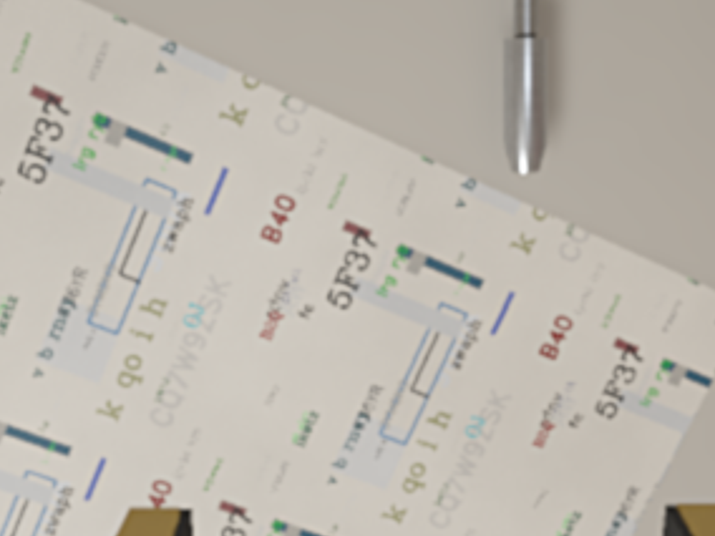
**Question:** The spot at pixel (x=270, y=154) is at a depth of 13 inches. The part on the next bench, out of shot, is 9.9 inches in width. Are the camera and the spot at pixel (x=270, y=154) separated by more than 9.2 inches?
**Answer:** yes

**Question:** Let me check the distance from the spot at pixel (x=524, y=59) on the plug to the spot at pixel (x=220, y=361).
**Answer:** 5.5 inches

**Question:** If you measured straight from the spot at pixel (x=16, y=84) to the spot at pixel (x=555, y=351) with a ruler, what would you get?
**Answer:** 7.8 inches

